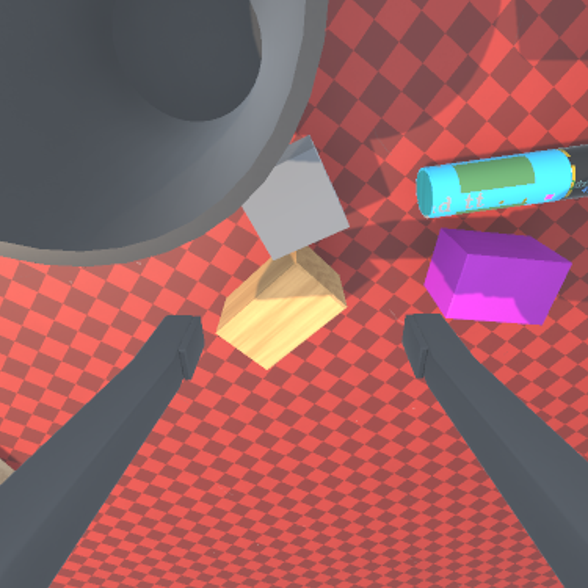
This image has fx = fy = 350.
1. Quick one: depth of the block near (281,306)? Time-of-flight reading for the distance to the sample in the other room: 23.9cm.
14.5cm.
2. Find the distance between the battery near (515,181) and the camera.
12.3cm.
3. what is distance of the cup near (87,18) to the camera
9.7cm.
